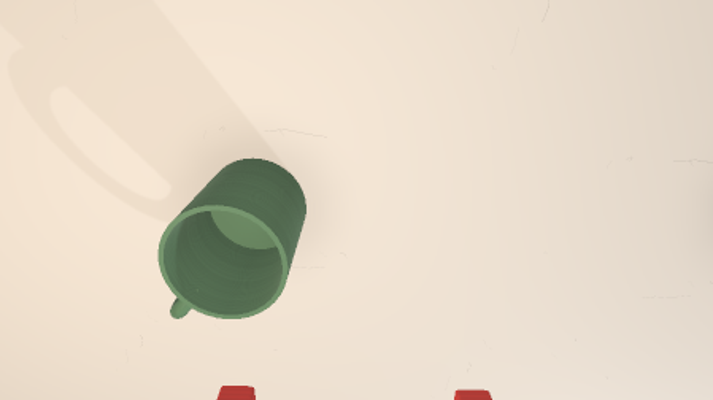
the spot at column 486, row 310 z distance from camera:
0.358 m
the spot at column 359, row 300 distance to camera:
0.357 m
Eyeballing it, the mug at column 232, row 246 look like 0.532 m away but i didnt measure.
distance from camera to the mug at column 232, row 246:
0.329 m
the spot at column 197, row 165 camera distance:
0.316 m
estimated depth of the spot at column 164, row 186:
0.323 m
